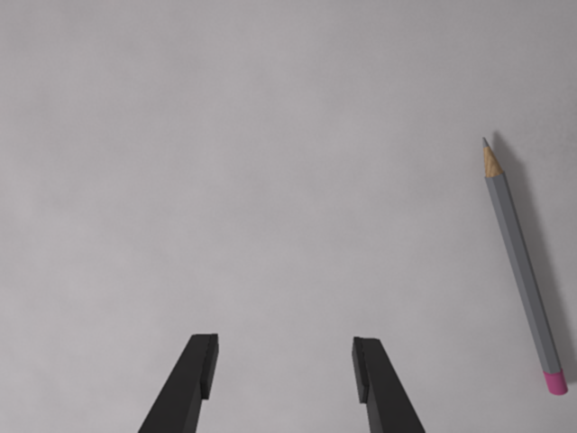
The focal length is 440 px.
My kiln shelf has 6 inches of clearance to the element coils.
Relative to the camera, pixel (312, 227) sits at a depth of 8 inches.
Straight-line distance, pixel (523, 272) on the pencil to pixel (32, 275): 10 inches.
